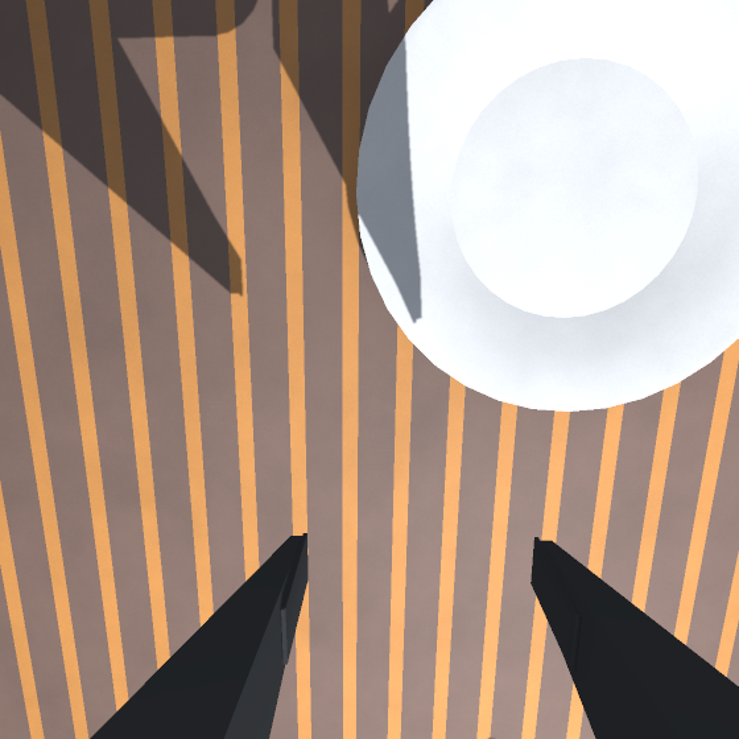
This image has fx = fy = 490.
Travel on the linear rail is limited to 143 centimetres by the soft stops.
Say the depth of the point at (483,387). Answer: 21.3 centimetres
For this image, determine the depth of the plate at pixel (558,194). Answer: 20.7 centimetres
